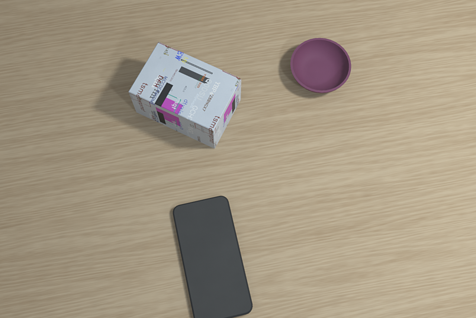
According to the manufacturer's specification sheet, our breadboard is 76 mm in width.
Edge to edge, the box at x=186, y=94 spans 130 mm.
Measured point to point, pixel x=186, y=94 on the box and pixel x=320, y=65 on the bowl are 203 mm apart.
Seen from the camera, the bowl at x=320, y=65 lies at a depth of 803 mm.
